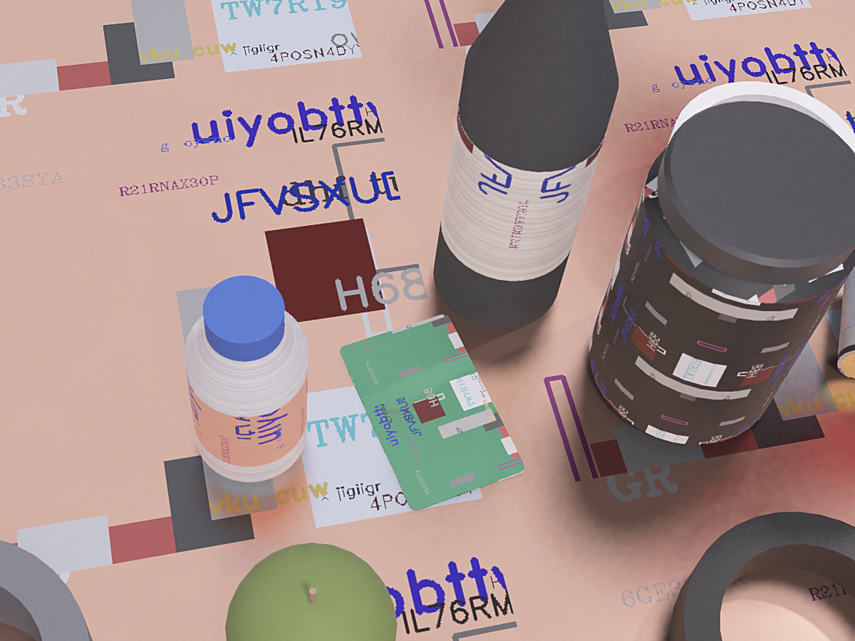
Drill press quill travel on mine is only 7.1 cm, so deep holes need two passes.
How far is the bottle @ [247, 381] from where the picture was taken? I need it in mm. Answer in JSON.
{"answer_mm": 499}
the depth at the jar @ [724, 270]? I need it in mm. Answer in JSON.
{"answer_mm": 482}
